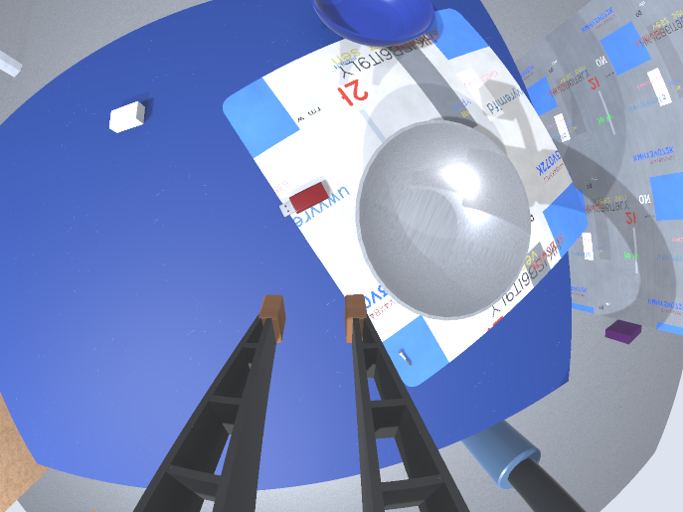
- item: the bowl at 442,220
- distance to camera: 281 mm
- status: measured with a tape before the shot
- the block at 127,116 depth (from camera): 226 mm
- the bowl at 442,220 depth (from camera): 281 mm
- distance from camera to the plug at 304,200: 261 mm
